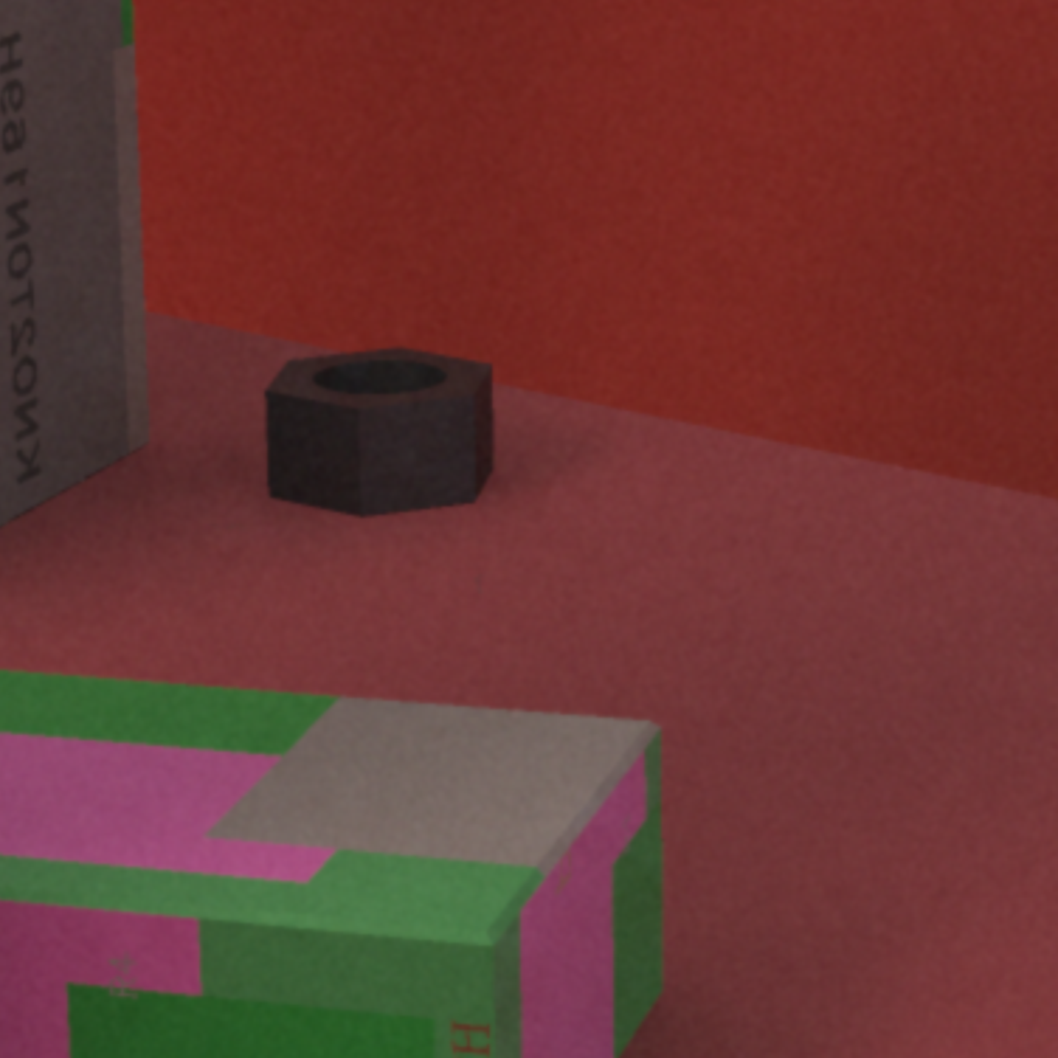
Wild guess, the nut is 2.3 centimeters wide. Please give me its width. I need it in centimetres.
2.7
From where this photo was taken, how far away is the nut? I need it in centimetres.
53.8
